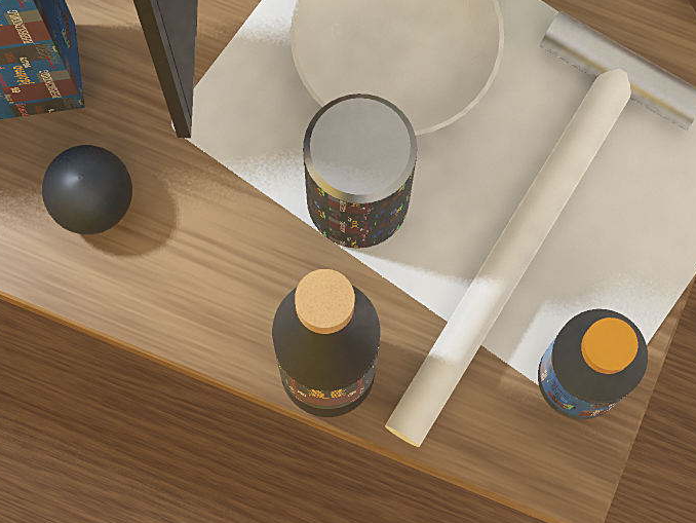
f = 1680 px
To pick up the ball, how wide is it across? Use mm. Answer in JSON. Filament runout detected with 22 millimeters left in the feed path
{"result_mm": 55}

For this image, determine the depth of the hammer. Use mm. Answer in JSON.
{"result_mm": 1059}

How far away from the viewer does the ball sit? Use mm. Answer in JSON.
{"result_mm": 1032}

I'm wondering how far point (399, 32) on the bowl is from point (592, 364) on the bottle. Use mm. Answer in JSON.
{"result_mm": 284}

